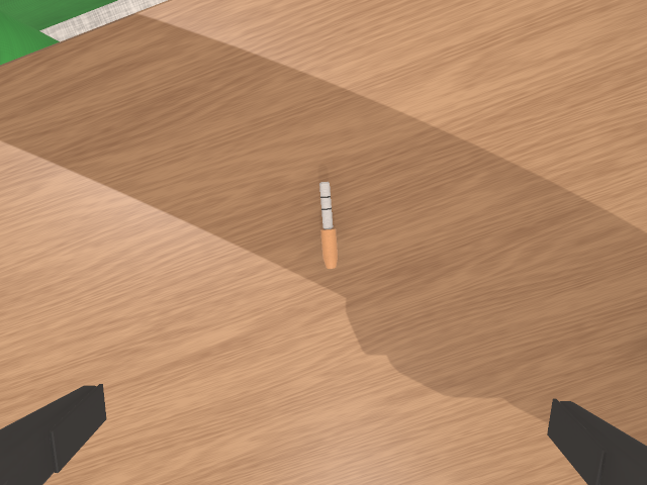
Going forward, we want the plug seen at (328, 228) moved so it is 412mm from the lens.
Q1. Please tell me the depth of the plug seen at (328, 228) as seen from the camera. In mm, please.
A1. 235

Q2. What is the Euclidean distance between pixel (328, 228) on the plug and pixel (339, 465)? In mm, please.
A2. 178

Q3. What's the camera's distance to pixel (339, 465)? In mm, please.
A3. 273

